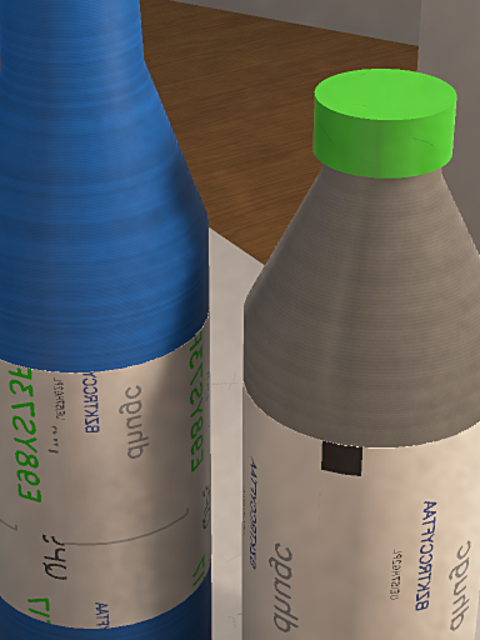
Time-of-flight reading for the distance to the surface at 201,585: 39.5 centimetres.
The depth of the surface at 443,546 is 35.4 centimetres.
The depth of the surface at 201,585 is 39.5 centimetres.
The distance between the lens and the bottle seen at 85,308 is 33.3 centimetres.
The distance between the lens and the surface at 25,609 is 38.1 centimetres.
